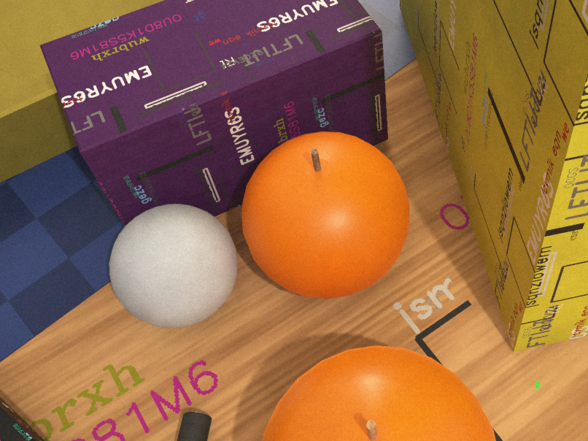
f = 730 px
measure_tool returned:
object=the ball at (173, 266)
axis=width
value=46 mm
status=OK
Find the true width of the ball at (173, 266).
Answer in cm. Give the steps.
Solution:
Actual size = 4.6 cm (your figure)
So the width is 4.6 cm.
